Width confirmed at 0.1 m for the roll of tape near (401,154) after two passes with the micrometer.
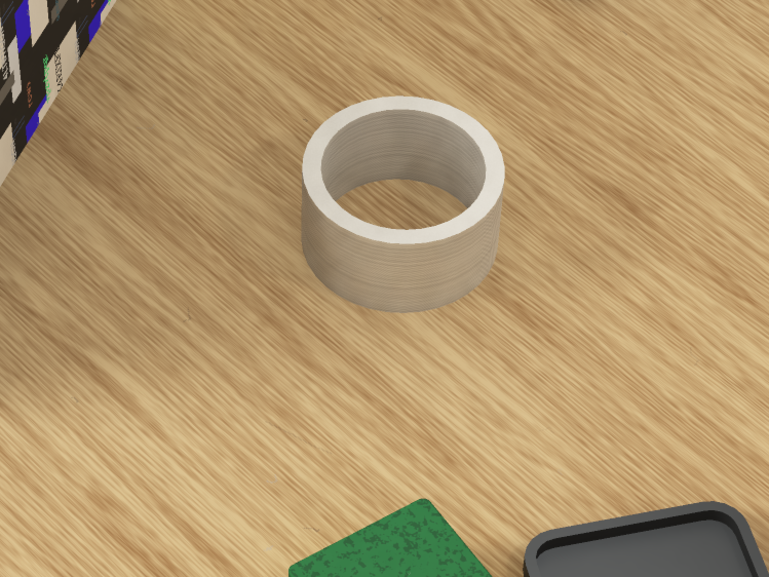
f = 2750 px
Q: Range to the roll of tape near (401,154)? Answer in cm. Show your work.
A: Real size = 10.0 cm (from the question)
Opposite edges: (302, 202), (501, 206)
Size in pixels = sqrt((501 - 302)^2 + (206 - 202)^2) = 199 px
Depth = focal length * real size / size in pixels = 2750 * 10.0 / 199 = 138.2 cm
